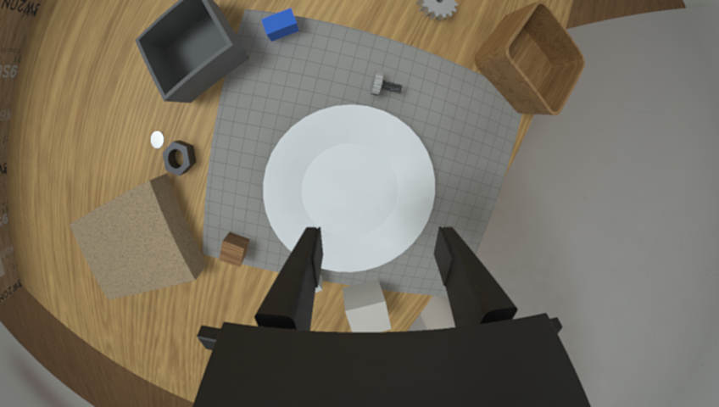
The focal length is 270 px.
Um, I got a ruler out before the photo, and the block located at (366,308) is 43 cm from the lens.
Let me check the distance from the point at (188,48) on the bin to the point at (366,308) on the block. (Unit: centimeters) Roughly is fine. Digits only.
52
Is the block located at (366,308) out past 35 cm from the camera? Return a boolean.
True
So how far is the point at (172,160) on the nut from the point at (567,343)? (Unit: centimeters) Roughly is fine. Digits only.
96
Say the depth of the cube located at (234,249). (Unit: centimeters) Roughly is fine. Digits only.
40
